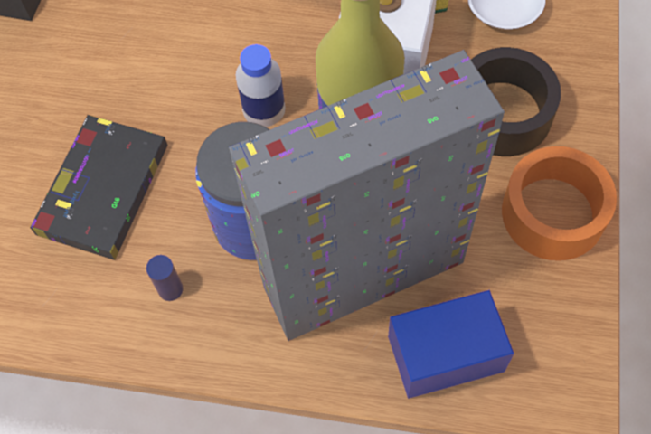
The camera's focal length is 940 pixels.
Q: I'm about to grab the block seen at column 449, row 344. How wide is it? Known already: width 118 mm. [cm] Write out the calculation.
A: Real size ≈ 11.8 cm (given)
There's nothing to calculate: the width is 11.8 cm.
